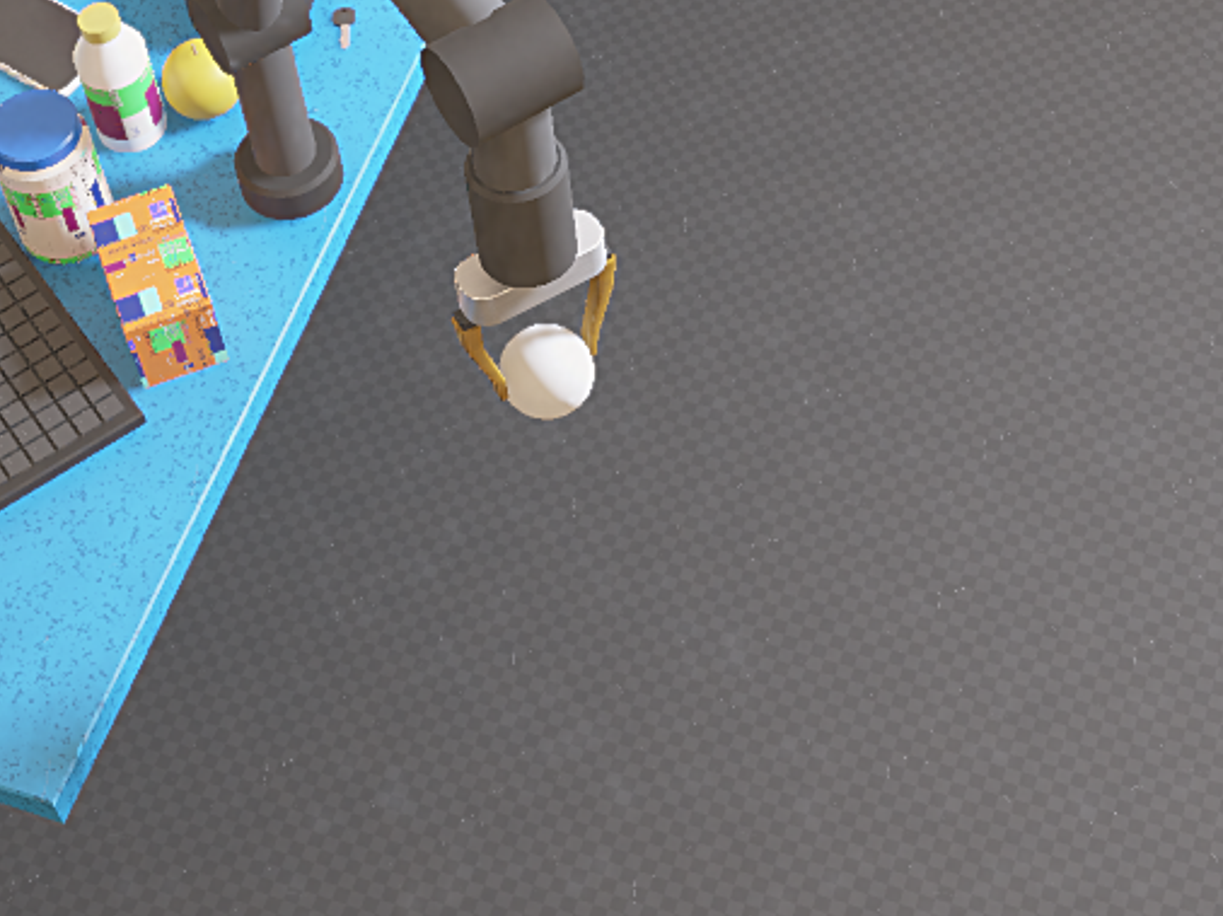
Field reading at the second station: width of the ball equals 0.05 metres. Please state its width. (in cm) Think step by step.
True span ≈ 5.0 cm (as stated)
No estimate is needed, so the answer is 5.0 cm.
